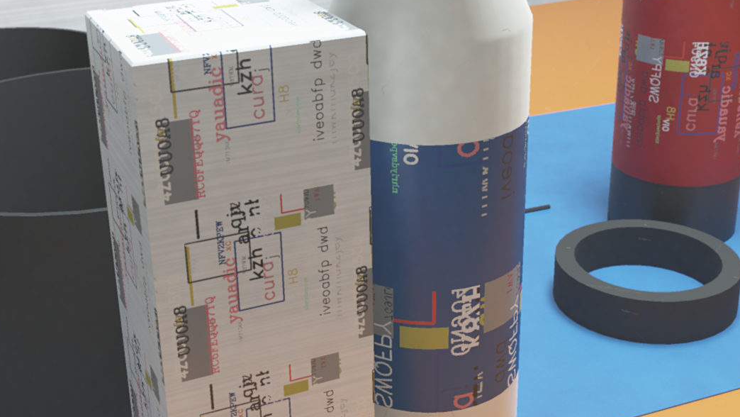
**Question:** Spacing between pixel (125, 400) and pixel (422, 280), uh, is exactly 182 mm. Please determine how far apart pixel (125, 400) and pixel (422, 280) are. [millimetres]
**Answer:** 182

